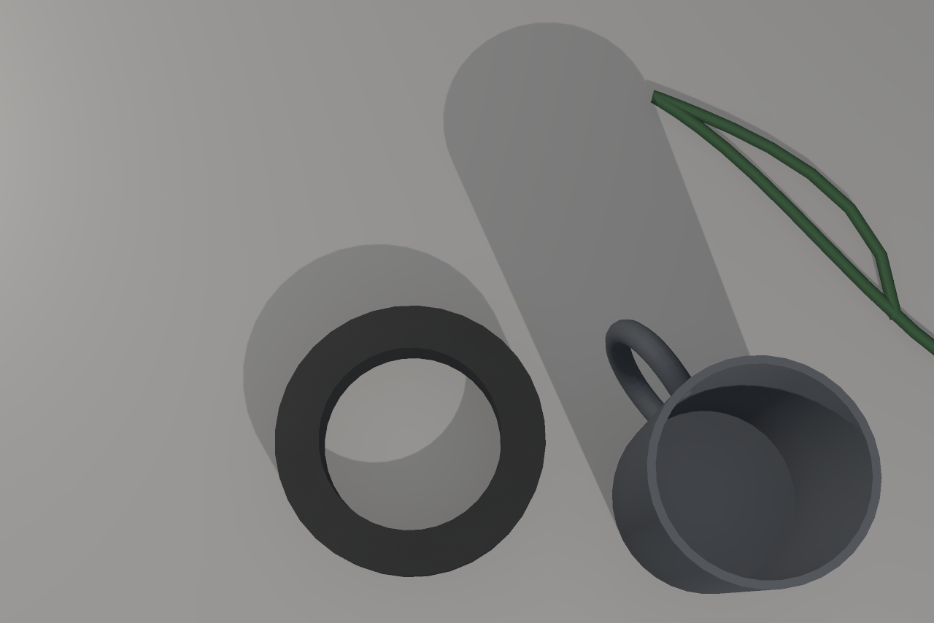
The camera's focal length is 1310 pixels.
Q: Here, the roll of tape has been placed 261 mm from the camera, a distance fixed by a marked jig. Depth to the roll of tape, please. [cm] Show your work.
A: Depth = 26.1 cm (from the question)
No estimate is needed, so the answer is 26.1 cm.
